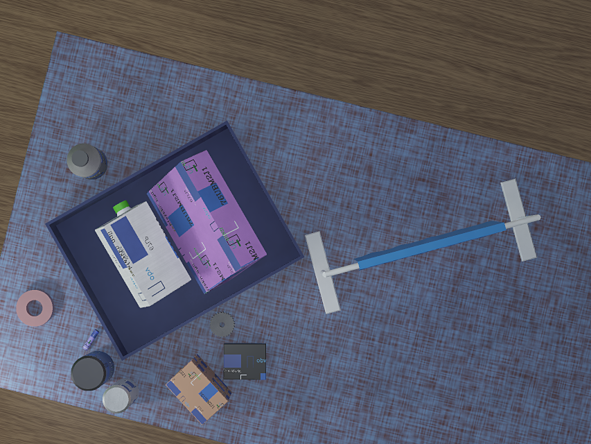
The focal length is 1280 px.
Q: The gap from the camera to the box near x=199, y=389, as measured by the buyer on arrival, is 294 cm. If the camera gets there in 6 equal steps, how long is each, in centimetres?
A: 49 cm
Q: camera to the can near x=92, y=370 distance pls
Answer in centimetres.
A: 298 cm
